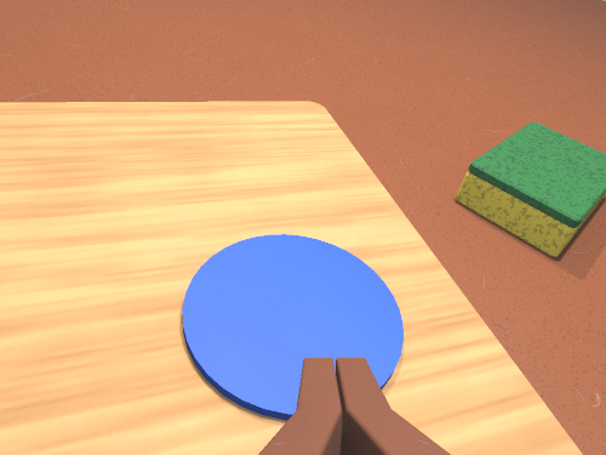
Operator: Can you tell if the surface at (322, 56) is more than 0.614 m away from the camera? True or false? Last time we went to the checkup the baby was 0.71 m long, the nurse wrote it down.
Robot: false
